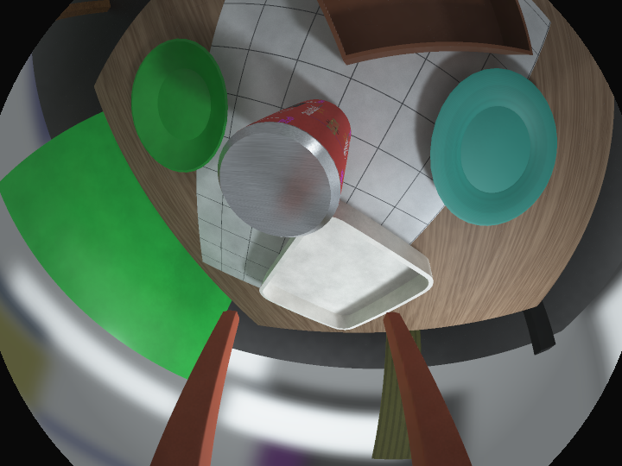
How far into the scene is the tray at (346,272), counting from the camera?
About 12.2 inches.
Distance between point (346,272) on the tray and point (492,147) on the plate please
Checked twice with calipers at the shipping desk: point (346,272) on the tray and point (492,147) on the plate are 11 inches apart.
11 inches.
